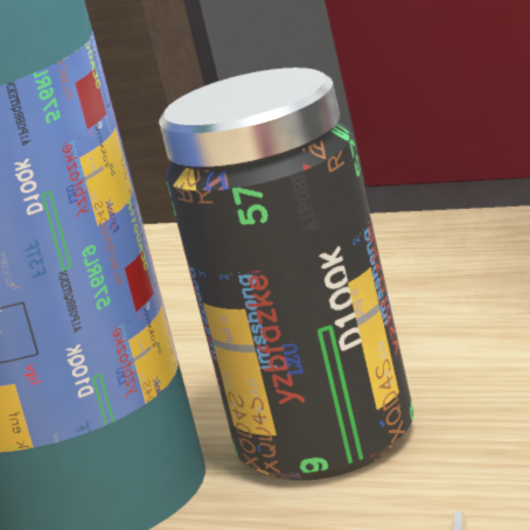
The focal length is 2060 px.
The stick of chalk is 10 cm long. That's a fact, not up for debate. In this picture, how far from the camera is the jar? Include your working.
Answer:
True size ~ 13.3 cm
Edge pixels: (238, 76), (338, 474)
Size in pixels = sqrt((338 - 238)**2 + (474 - 76)**2) = 410 px
Depth = focal length * true size / size in pixels = 2060 * 13.3 / 410 = 66.8 cm
